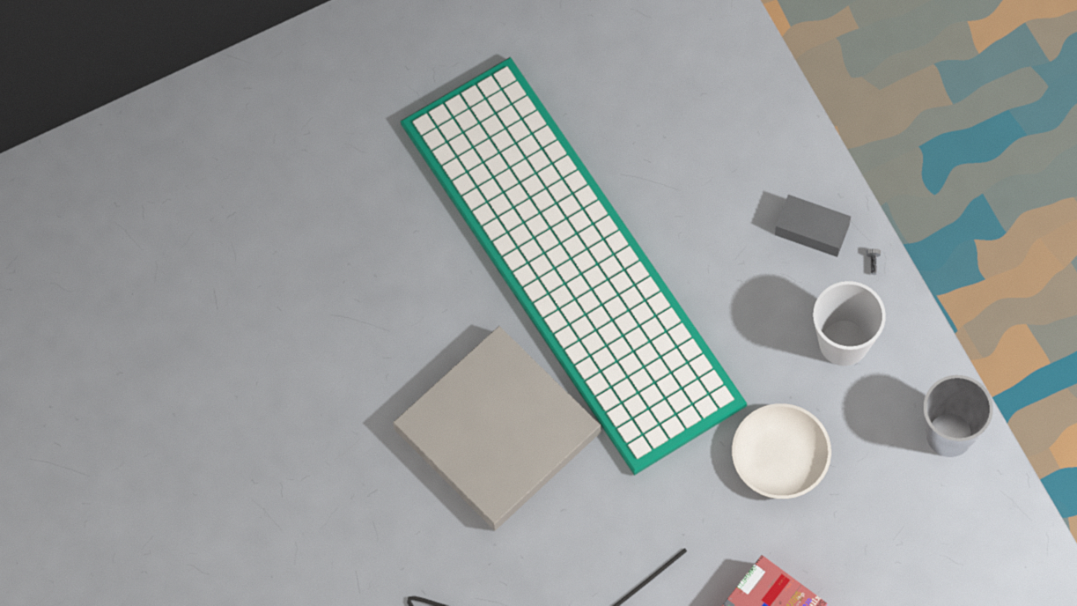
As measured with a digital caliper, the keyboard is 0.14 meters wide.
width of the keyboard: 0.14 meters.
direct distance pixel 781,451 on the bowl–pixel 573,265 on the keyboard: 0.3 meters.
